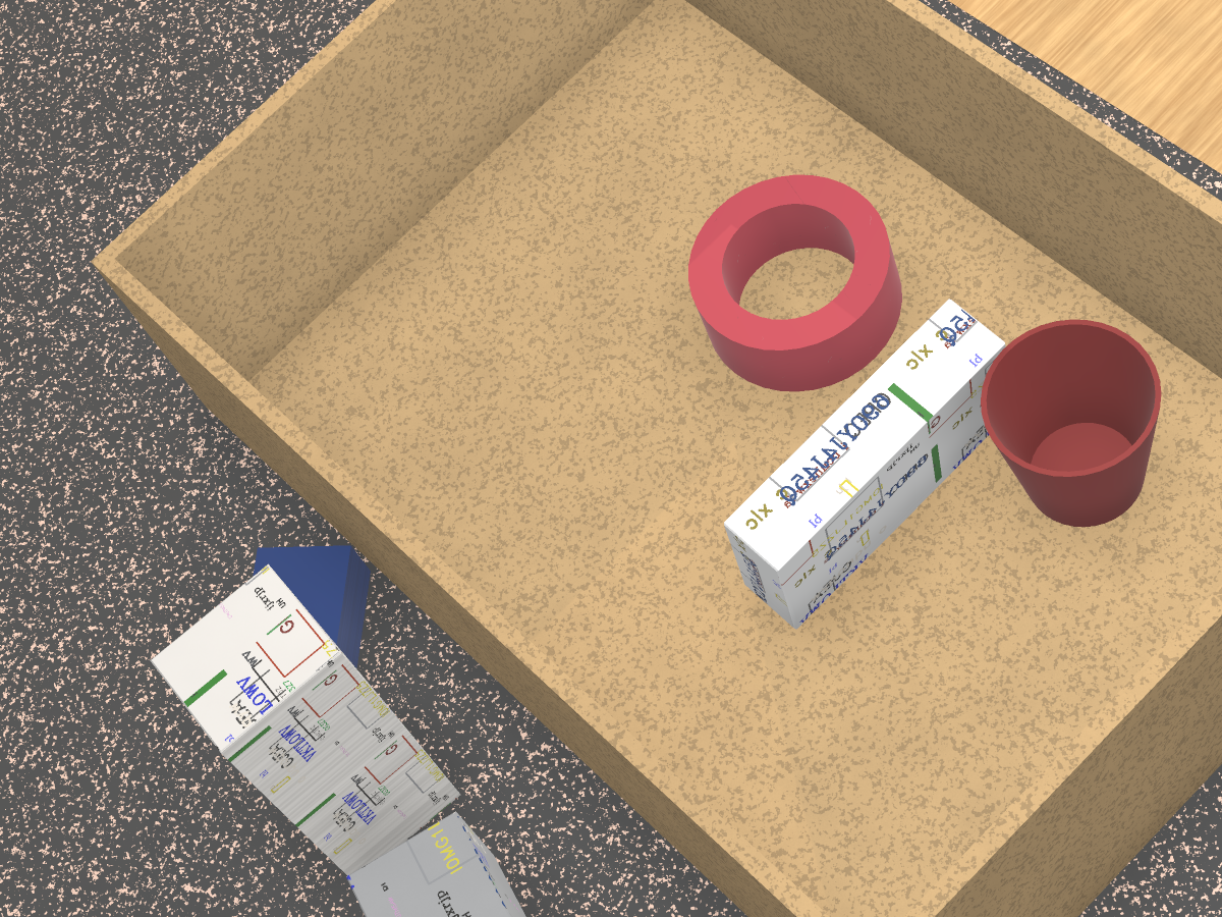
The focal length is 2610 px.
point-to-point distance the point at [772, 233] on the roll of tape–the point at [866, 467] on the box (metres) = 0.21
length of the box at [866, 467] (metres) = 0.19
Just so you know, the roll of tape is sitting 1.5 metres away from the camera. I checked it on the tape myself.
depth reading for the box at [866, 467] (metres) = 1.34
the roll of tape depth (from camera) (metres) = 1.5
